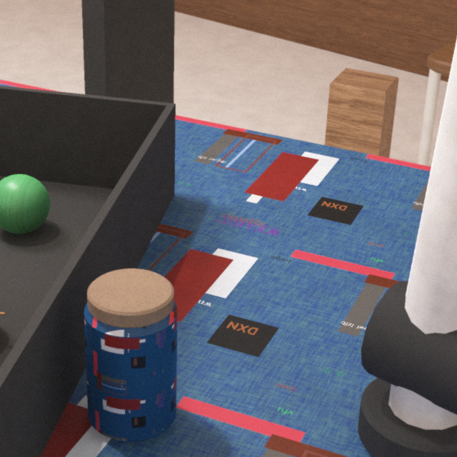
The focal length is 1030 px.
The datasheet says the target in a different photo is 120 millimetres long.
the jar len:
143 millimetres
